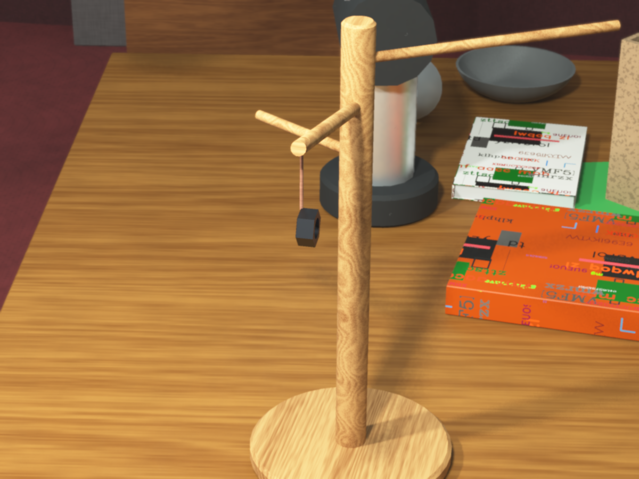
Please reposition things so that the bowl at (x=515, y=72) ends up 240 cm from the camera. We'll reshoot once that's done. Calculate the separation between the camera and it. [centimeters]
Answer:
183.9 centimeters
